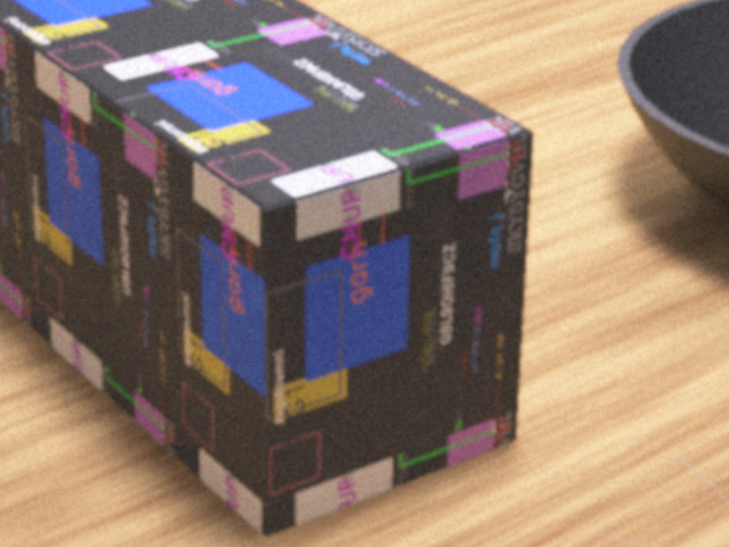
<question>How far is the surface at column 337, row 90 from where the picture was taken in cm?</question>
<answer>It's about 43.9 centimeters away.</answer>
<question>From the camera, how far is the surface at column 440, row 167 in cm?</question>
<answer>About 41.3 centimeters from the camera.</answer>
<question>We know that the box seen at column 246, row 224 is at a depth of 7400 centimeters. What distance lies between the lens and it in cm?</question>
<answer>Roughly 39.9 centimeters. The 7400 centimeters figure must have the wrong number or unit.</answer>
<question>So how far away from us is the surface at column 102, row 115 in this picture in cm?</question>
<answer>The camera is 43.7 centimeters from the surface at column 102, row 115.</answer>
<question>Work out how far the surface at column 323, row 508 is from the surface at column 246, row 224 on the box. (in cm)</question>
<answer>My estimate is 6.6 centimeters.</answer>
